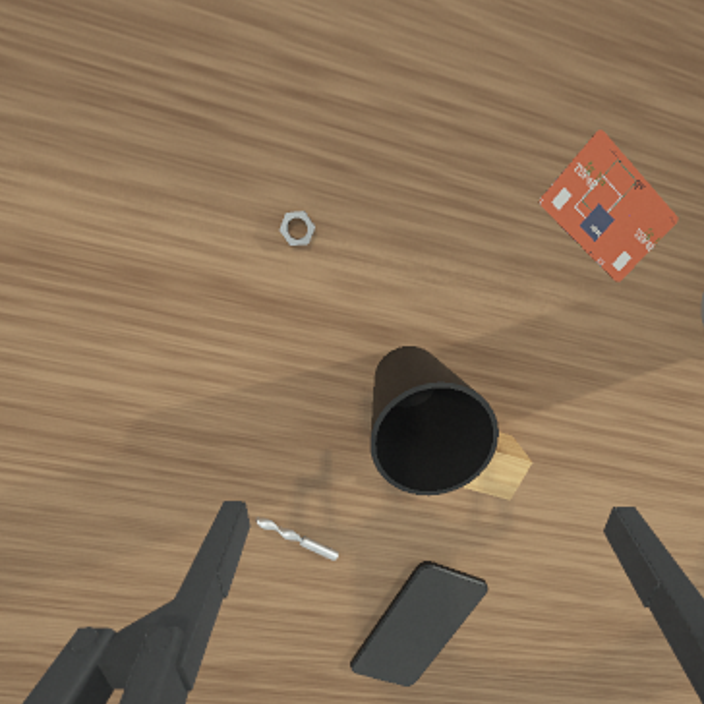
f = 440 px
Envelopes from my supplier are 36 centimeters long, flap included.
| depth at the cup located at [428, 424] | 30.6 centimeters |
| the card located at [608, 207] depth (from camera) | 29.5 centimeters |
